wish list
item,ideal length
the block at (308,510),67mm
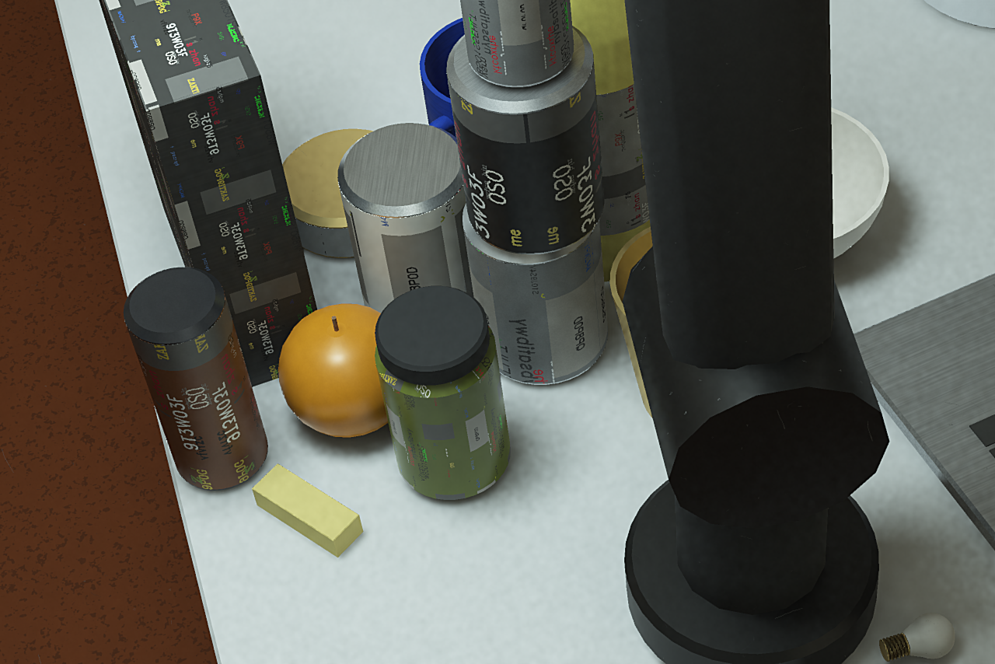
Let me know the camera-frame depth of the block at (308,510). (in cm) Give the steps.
Real size ≈ 6.3 cm
Opposite edges: (261, 480), (354, 540)
Size in pixels = √((354 - 261)² + (540 - 480)²) = 111 px
Focal length ≈ 2030 px
Distance from the camera = focal length · real size / size in pixels = 2030 · 6.3 / 111 = 115.2 cm
